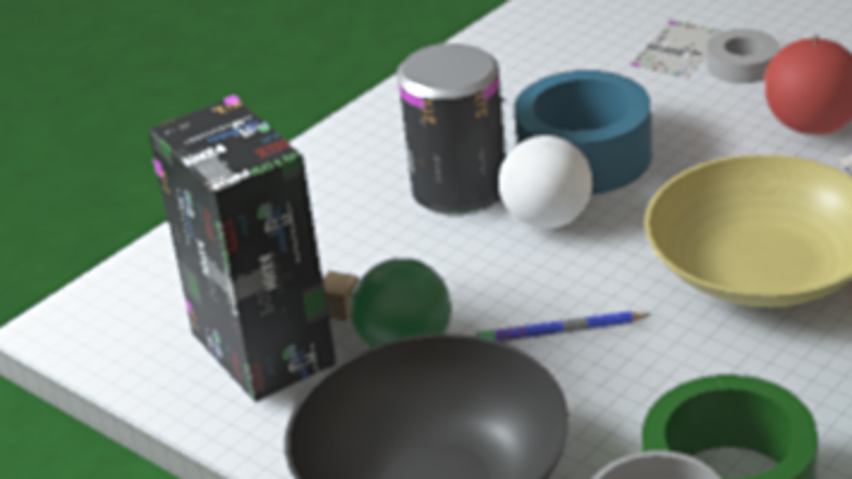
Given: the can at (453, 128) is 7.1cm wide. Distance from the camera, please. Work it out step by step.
Physical size = 7.1 cm (from the question)
Edge pixels: (405, 134), (503, 124)
Apparent size = √((503 − 405)² + (134 − 124)²) = 99 px
Focal length ≈ 1720 px
Depth = focal length × physical size / apparent size = 1720 × 7.1 / 99 = 123.4 cm
